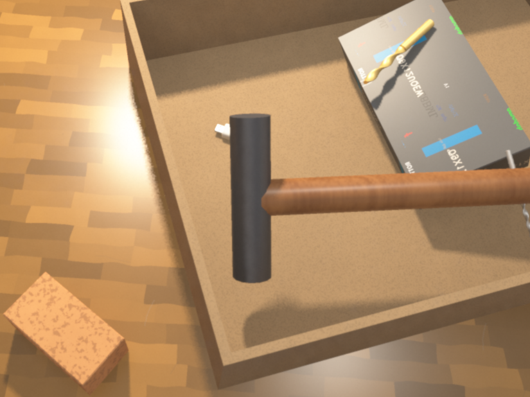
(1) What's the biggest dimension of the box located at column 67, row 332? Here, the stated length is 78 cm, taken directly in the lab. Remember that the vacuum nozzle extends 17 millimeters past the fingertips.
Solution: About 78 millimeters, going by the photo. Is 78 cm a typo?
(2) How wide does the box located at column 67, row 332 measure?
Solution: 40 millimeters
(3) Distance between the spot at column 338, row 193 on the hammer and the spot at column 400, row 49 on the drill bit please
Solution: 160 millimeters
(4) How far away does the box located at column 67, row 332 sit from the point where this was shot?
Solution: 392 millimeters
